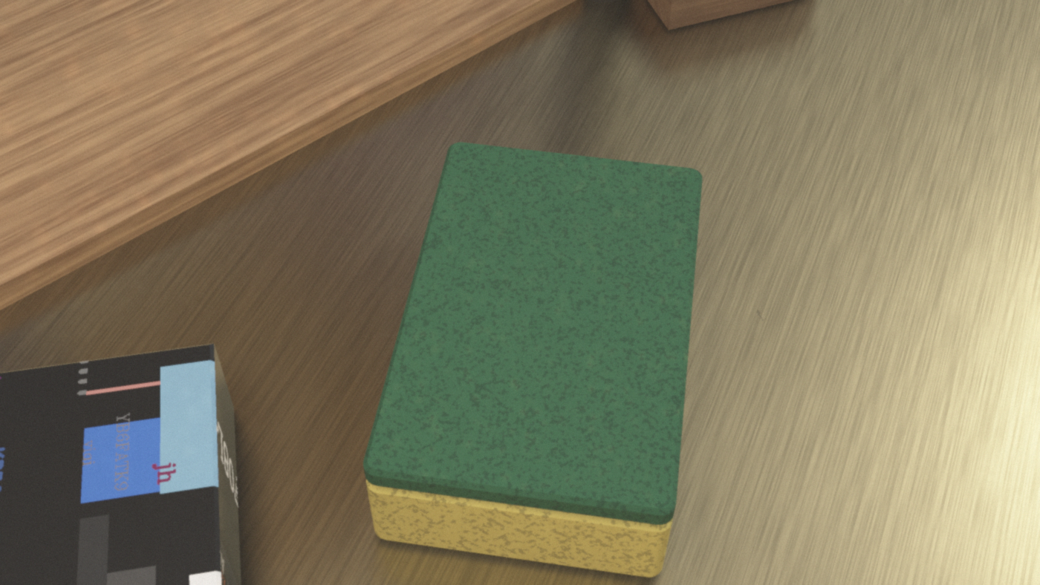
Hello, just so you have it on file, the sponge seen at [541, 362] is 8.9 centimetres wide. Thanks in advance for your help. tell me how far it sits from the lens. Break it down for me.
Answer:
Real size = 8.9 cm (given)
Opposite edges: (398, 334), (685, 374)
Size in the image = √((685 - 398)² + (374 - 334)²) = 290 px
Focal length ≈ 1220 px
Depth = focal length × real size / size in the image = 1220 × 8.9 / 290 = 37.4 cm
